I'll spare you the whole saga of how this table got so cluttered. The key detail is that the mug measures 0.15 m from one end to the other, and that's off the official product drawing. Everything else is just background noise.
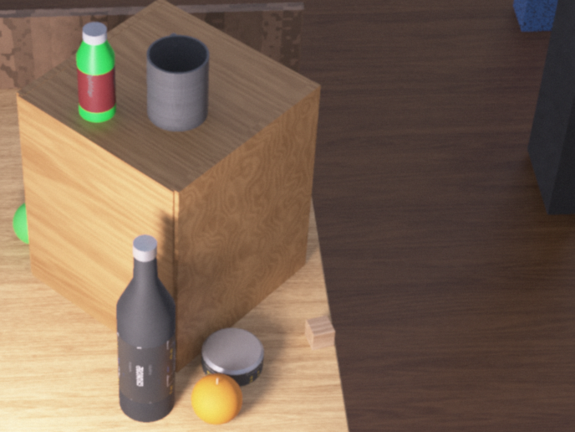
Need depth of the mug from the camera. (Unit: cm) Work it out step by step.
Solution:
Actual size ≈ 15.0 cm, as given
Endpoints: (178, 35), (178, 131)
Apparent size = 131 - 35 = 96 px
Focal length ≈ 1630 px
Depth = focal length × actual size / apparent size = 1630 × 15.0 / 96 = 254.7 cm
